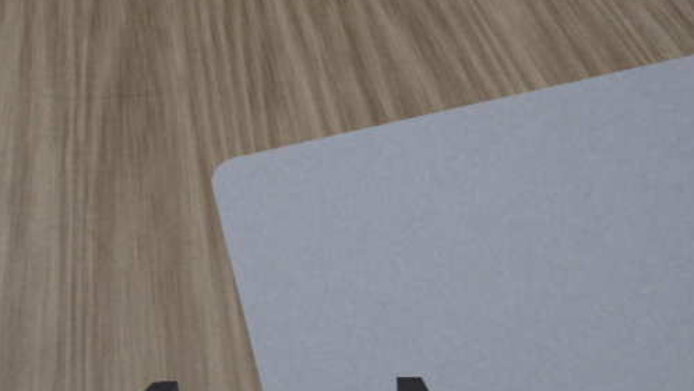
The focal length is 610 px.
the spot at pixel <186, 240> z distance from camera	26.4 cm
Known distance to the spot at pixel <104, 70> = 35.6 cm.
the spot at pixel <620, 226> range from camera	29.8 cm
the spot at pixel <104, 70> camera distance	35.6 cm
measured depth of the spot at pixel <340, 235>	29.1 cm
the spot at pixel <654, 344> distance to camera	26.2 cm
